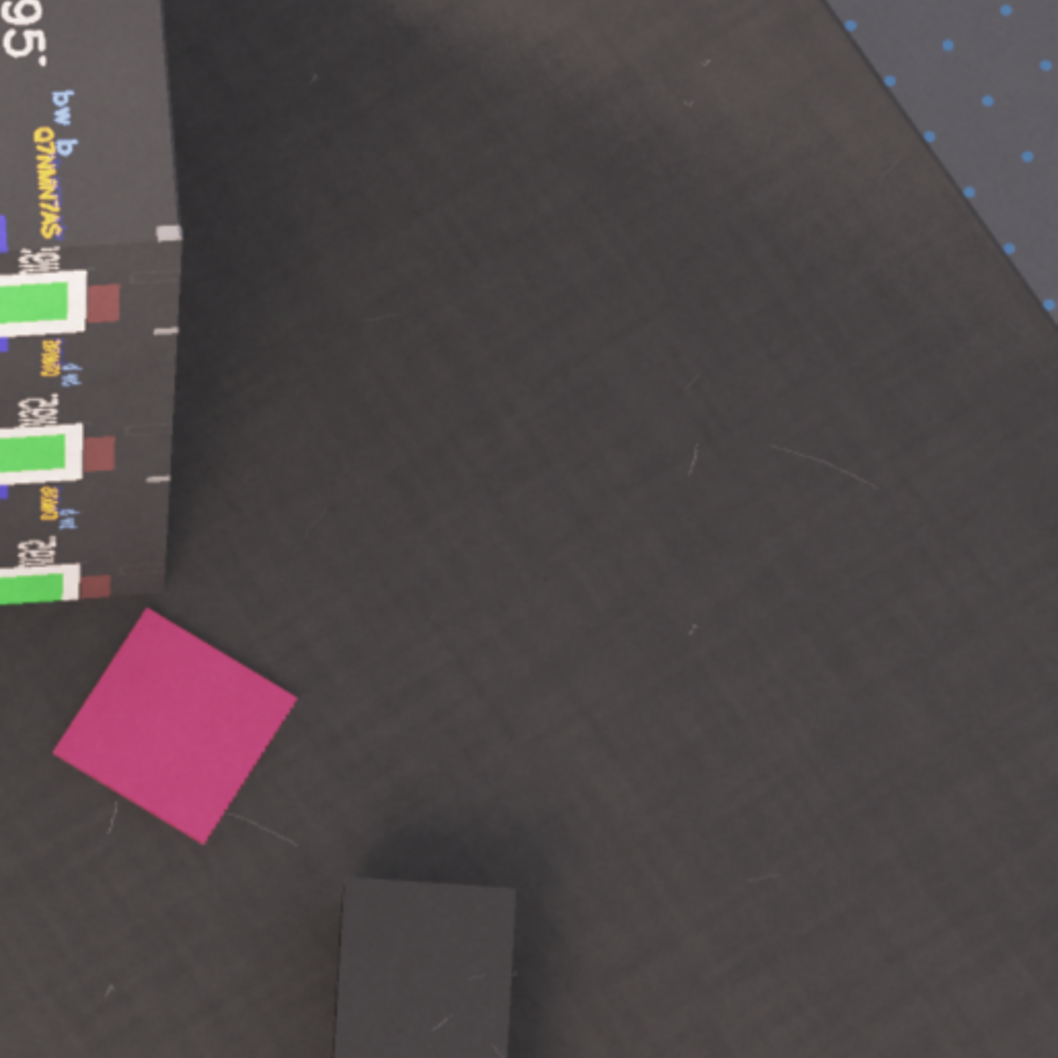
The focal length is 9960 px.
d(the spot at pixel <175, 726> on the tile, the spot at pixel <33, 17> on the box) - 0.31 meters.
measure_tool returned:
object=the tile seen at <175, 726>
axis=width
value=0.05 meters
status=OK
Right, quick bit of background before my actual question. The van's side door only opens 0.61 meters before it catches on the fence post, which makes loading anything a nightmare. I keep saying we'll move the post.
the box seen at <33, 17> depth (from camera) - 2.58 meters.
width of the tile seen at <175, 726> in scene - 0.05 meters.
